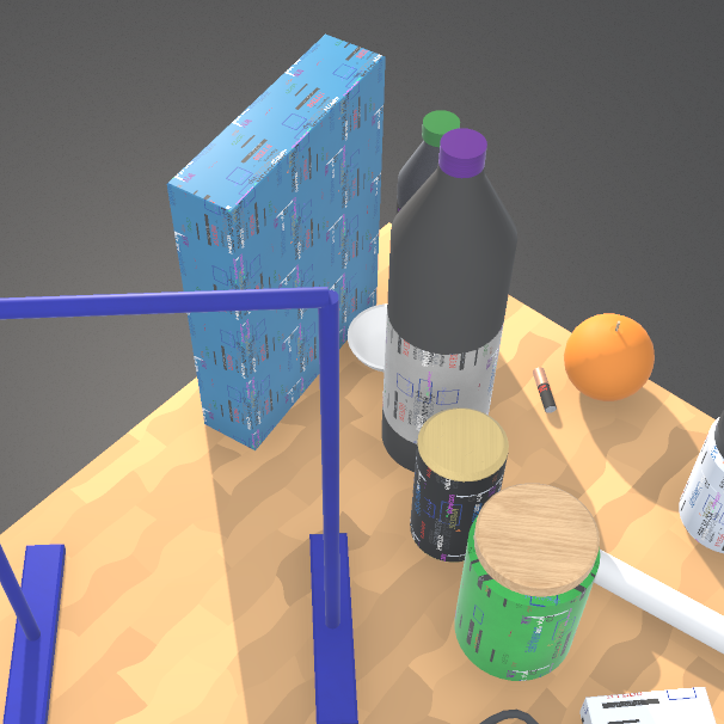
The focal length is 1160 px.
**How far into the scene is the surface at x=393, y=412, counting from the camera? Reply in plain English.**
It's about 0.933 m away.

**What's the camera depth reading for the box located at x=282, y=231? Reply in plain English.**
Around 0.854 m.

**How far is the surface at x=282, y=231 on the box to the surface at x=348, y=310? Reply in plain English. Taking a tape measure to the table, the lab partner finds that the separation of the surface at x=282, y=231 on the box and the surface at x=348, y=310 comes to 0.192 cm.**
Roughly 0.192 m. The 0.192 cm figure must have the wrong number or unit.

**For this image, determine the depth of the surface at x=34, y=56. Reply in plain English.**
The surface at x=34, y=56 sits about 2.742 m away.

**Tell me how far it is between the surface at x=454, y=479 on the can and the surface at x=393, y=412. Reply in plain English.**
Somewhere around 0.125 m.

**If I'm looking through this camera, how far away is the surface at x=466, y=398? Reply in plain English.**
Roughly 0.895 m from the viewpoint.

